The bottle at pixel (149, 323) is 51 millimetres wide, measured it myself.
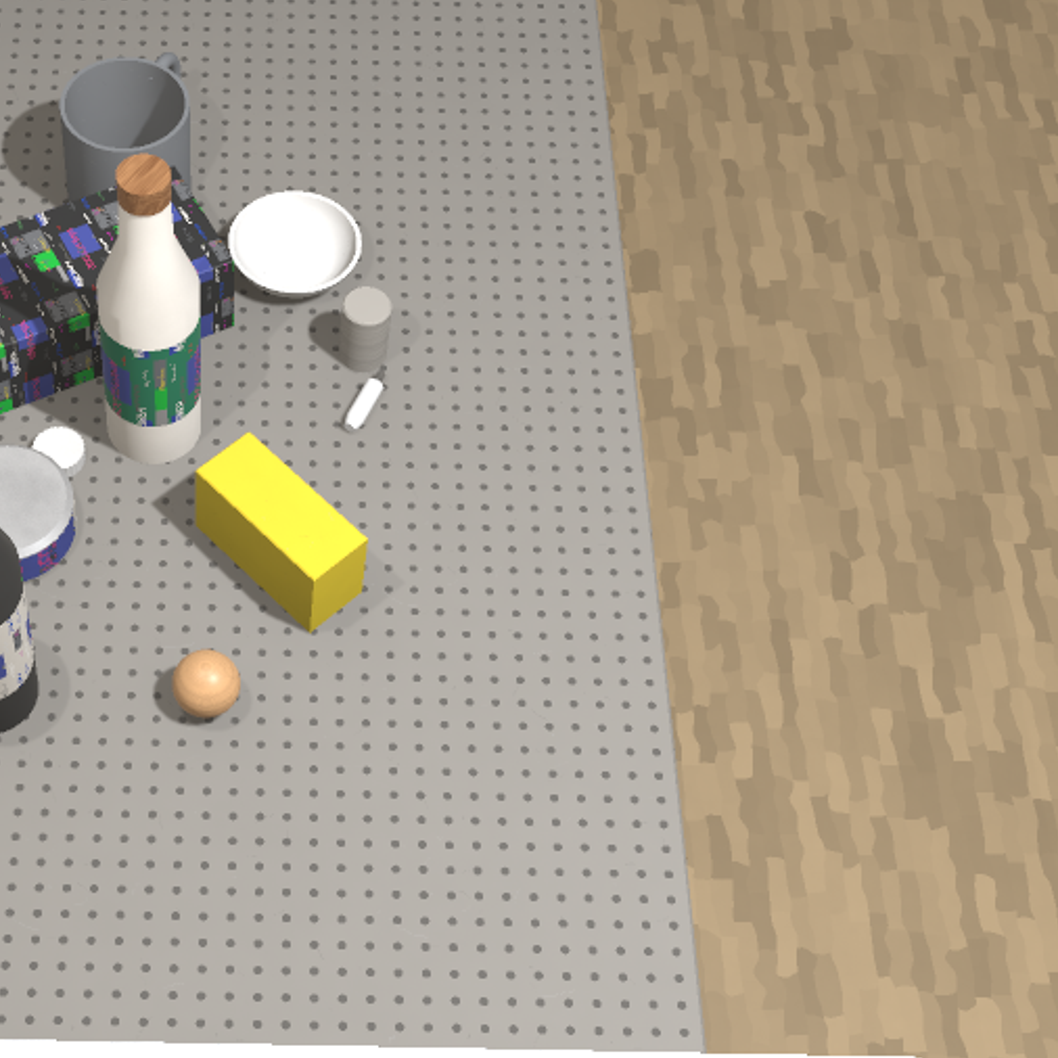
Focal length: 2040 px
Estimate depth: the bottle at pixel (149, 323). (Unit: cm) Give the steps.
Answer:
Real span: about 5.1 cm (given)
Opposite edges: (99, 309), (199, 309)
Apparent span = 199 - 99 = 100 px
Distance from the camera = focal length * real span / apparent span = 2040 * 5.1 / 100 = 104.0 cm
